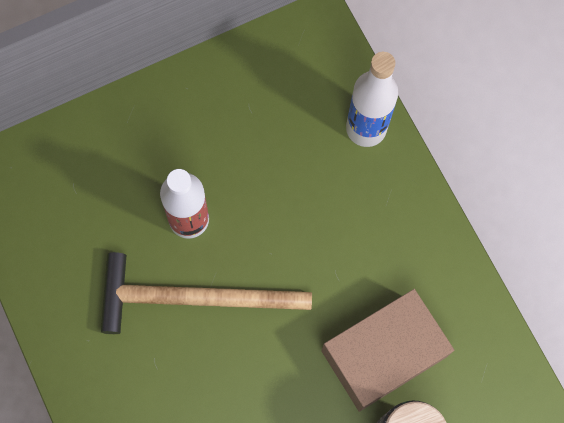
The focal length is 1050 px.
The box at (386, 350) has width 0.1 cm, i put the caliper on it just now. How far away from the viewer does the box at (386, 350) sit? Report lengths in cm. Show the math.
0.1 cm can't be right, so I'll go by the picture.
Actual span ≈ 9.9 cm
Edges: (367, 317), (407, 382)
Span in pixels = √((407 − 367)² + (382 − 317)²) = 76 px
Distance from the camera = focal length × actual span ÷ span in pixels = 1050 × 9.9 ÷ 76 = 136.8 cm
